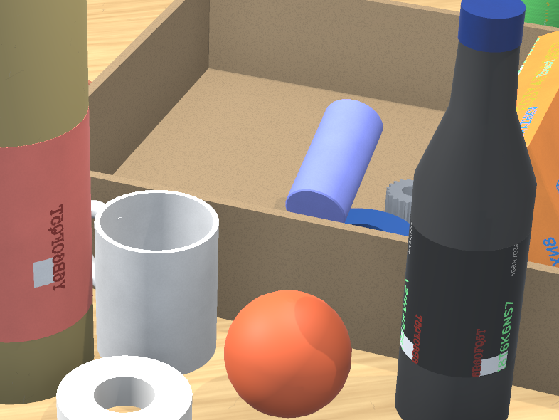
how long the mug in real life 95 millimeters
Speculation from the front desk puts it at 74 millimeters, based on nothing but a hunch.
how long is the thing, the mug 95 millimeters
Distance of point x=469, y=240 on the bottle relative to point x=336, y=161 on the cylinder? 197 millimeters
